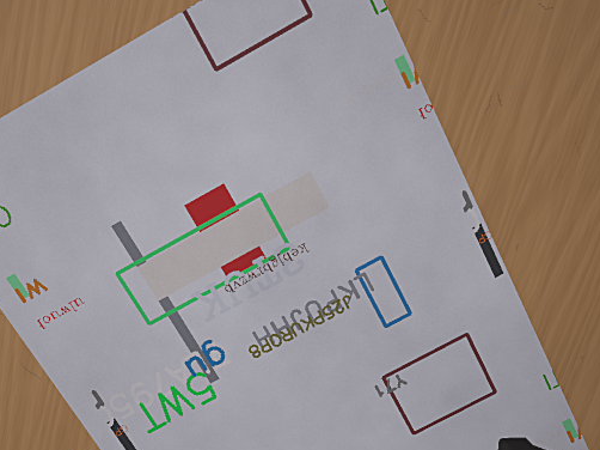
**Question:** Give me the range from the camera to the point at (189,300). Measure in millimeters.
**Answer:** 214 mm

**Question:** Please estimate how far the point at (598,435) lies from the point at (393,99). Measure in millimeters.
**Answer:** 196 mm

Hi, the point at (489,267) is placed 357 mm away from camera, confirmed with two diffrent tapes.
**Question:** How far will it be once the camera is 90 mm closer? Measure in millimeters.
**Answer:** 267 mm

